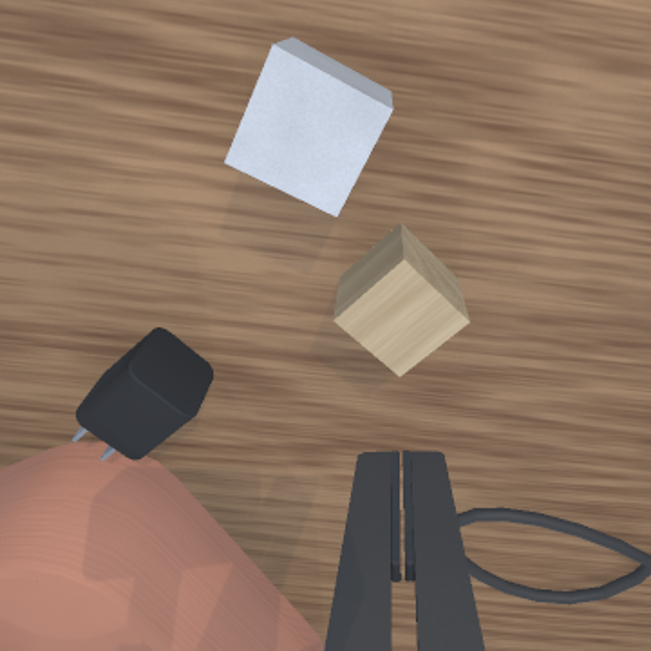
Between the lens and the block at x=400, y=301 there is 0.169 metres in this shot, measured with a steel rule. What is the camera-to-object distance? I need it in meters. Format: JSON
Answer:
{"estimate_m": 0.169}
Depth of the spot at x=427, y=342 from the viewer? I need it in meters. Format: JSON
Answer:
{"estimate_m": 0.176}
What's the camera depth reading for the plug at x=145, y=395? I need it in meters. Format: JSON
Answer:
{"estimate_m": 0.197}
